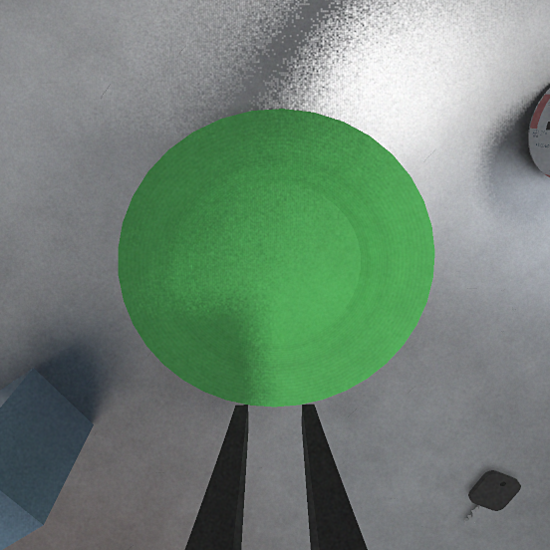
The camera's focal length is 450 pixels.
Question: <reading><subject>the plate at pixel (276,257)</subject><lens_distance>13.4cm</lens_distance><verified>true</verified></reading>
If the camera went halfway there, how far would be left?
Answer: 6.7cm

